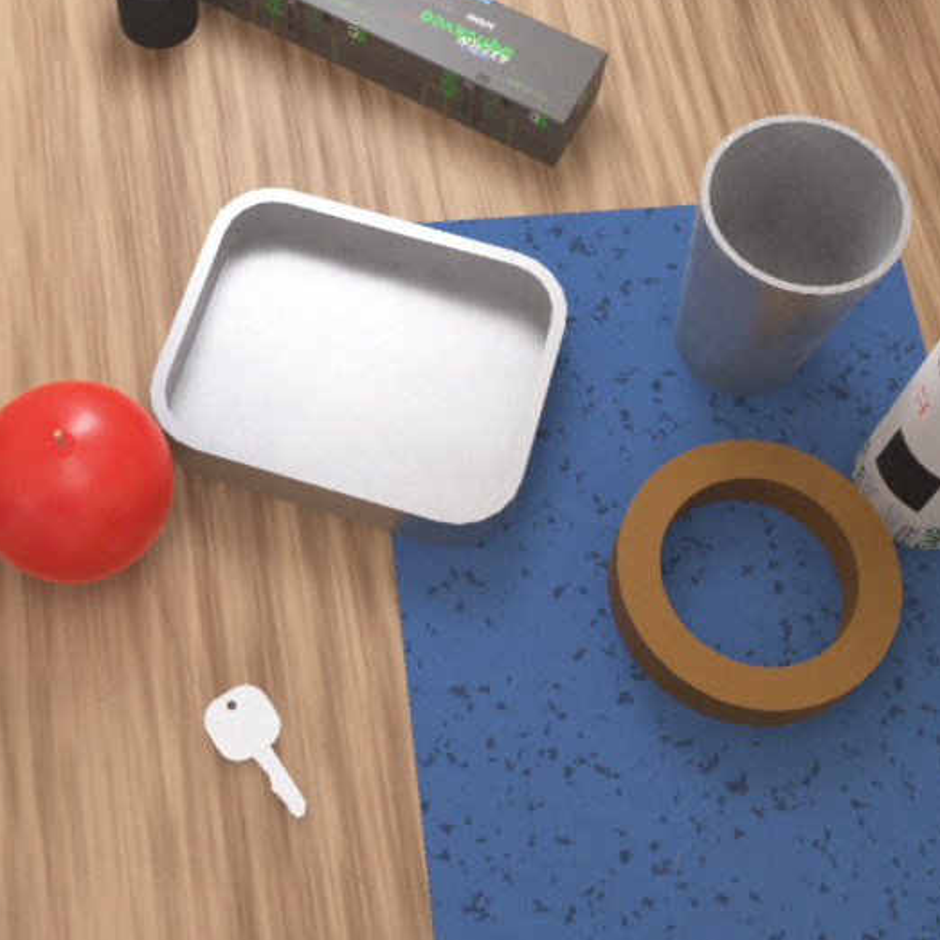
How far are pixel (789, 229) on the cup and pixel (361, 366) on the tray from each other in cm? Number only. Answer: 18.4
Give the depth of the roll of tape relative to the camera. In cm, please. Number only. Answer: 68.4
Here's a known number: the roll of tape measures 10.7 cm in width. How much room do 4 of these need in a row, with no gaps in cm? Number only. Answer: 42.8
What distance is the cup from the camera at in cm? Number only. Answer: 70.4
